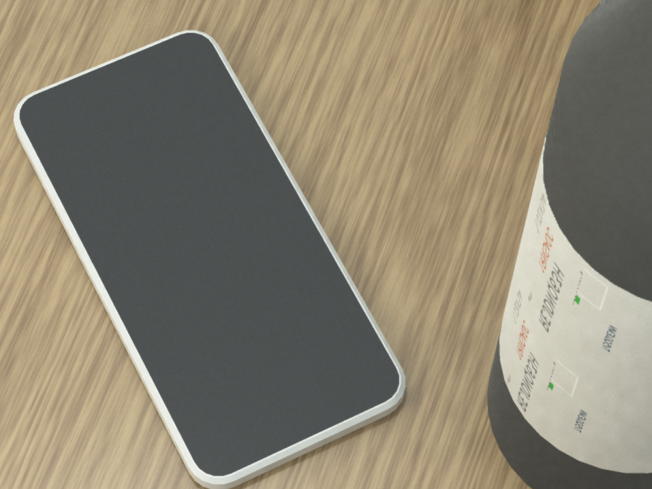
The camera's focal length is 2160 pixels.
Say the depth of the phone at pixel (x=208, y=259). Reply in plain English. Its depth is about 681 mm.
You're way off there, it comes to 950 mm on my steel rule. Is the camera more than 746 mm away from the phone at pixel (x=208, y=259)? yes
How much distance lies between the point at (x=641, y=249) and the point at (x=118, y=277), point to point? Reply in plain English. 312 mm
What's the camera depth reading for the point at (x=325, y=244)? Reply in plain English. 955 mm.
